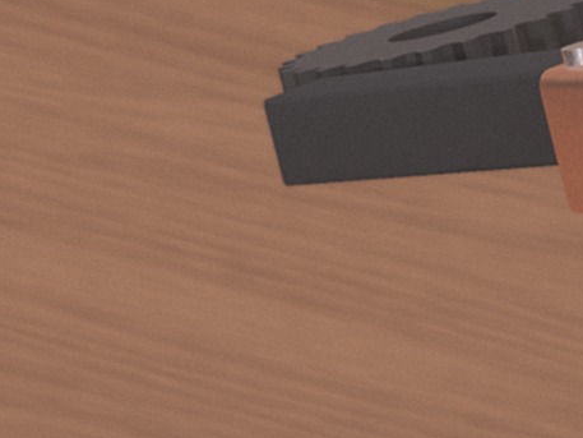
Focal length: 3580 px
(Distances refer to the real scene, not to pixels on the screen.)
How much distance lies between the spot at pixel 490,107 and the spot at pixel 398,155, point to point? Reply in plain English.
~0.016 m

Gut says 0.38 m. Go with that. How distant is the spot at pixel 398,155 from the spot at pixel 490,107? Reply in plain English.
Close to 0.016 m.

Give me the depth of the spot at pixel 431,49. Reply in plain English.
That's 0.375 m.

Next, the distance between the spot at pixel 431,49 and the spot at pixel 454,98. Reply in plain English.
Straight line: 0.024 m.

